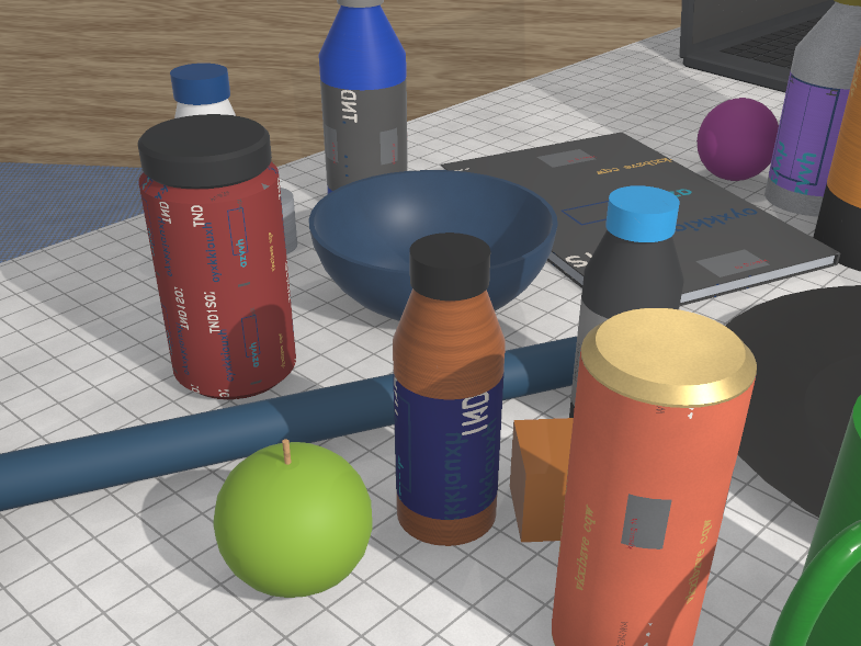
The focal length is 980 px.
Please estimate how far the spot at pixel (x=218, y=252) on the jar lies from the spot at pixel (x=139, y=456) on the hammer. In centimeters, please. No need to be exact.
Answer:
10 cm
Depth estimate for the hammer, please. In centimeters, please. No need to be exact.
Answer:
44 cm
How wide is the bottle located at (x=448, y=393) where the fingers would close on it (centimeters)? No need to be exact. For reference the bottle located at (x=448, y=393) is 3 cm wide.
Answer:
3 cm
